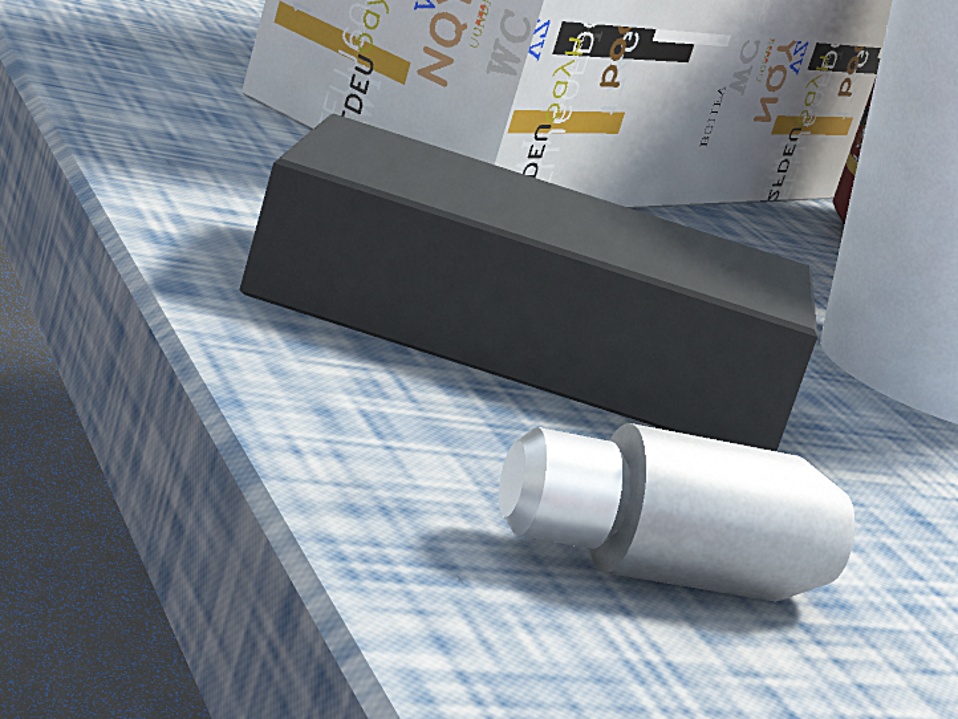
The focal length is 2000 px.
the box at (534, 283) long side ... 8.7 cm
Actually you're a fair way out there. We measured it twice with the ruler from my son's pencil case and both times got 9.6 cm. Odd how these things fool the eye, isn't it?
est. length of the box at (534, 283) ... 9.6 cm
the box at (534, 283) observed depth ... 33.8 cm
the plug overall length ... 5.1 cm
